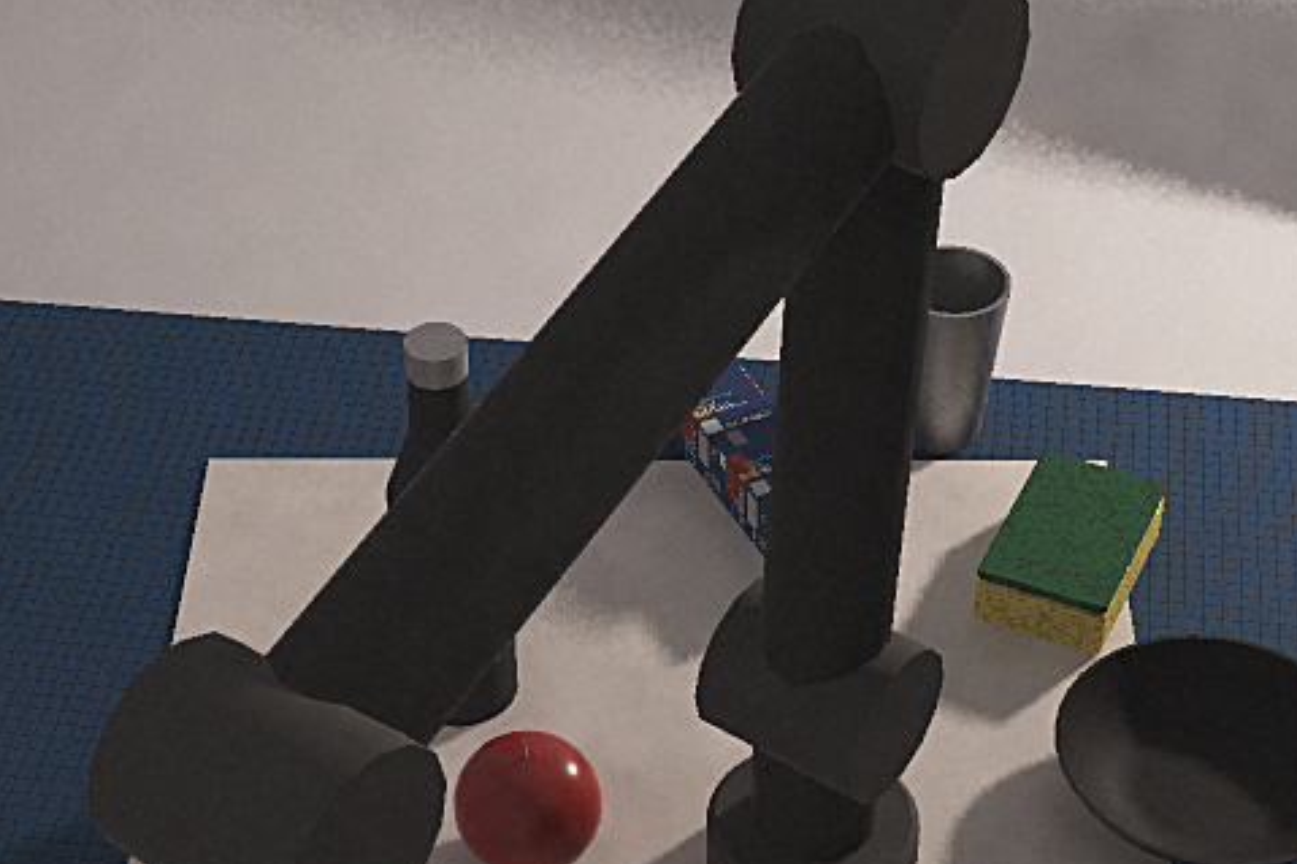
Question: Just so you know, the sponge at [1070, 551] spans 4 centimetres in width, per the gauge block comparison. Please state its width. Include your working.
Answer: True size ≈ 4.0 cm (given)
So the width is 4.0 cm.
